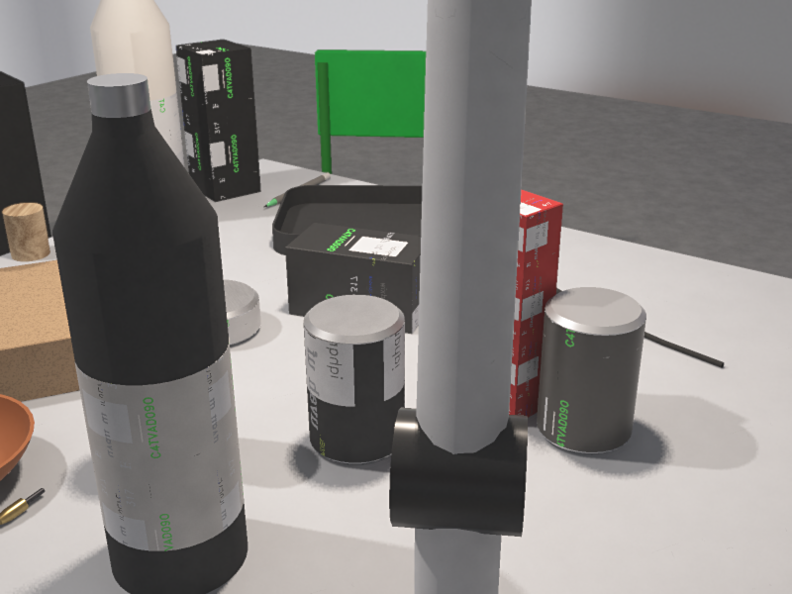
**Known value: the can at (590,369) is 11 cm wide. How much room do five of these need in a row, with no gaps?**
55 cm

